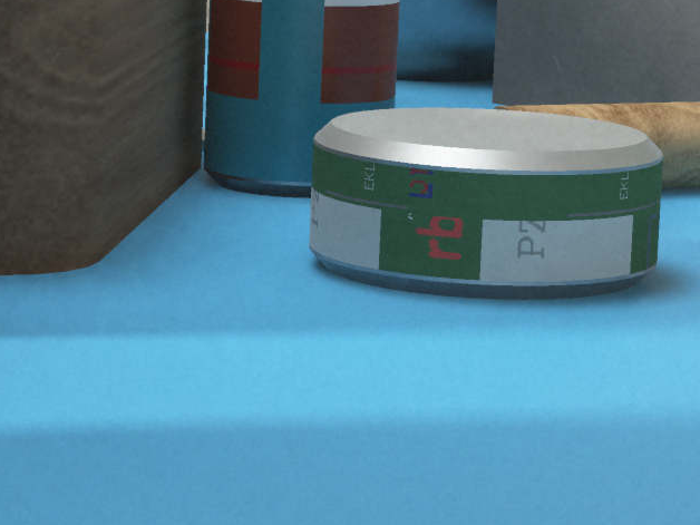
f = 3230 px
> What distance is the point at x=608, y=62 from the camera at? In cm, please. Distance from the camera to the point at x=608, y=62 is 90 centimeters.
90 centimeters
